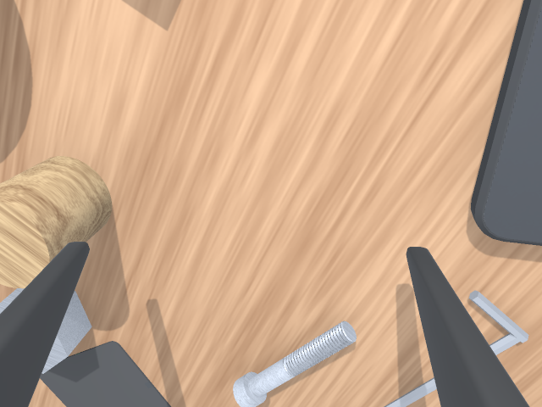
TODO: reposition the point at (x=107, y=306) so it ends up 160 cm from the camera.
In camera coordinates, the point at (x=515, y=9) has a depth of 10.2 cm.
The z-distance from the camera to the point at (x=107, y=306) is 17.2 cm.
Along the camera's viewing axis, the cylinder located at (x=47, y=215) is 12.1 cm out.
